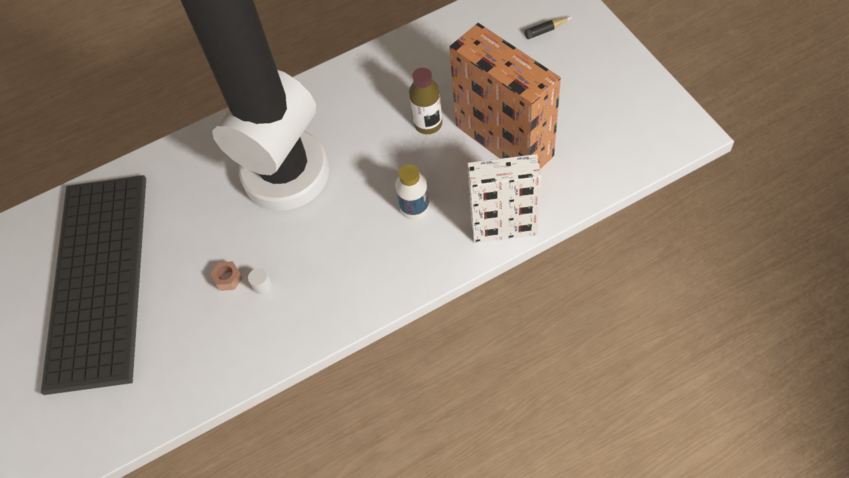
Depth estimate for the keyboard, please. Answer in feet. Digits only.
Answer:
4.2
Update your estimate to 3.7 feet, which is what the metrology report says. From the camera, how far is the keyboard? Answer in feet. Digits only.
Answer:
3.7
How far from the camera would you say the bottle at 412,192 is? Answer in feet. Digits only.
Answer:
3.6
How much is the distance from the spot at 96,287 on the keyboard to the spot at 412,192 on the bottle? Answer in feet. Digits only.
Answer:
1.4
